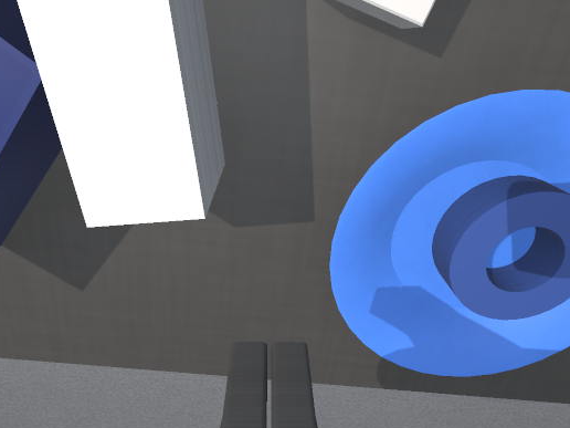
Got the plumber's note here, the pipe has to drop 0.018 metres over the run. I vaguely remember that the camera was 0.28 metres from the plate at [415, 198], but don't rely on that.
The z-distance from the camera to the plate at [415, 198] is 0.171 metres.
